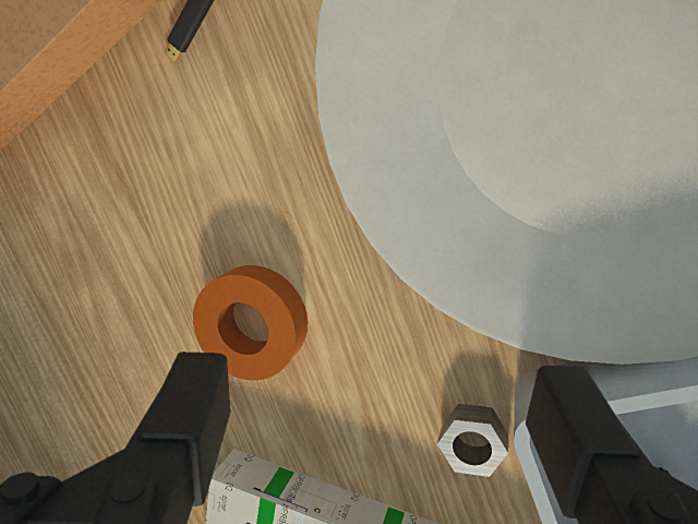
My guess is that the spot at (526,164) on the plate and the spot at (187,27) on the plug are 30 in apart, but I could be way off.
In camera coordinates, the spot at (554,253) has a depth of 10 in.
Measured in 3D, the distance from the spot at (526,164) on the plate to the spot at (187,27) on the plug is 7 in.
